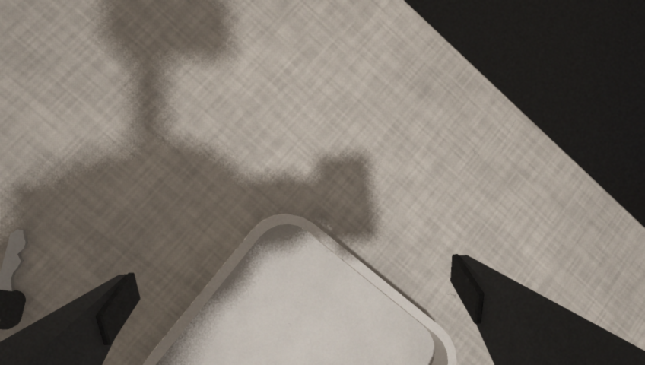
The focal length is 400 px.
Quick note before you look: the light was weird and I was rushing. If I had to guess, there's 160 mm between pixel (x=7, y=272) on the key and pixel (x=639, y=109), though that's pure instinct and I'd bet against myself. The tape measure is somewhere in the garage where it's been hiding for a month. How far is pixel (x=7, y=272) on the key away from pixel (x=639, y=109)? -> 1743 mm
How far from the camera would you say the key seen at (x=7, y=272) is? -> 216 mm
